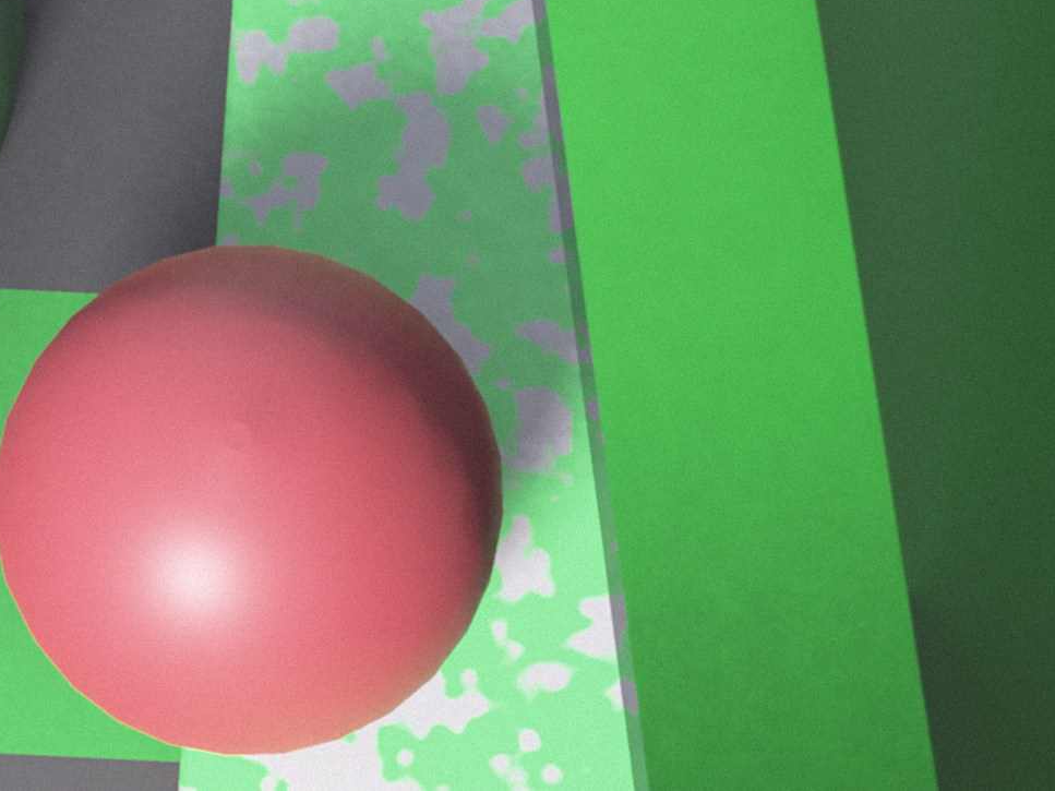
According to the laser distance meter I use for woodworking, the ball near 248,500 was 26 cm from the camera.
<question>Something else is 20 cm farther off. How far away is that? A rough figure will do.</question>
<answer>46 cm</answer>
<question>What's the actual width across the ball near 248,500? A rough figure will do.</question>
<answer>about 4 cm</answer>
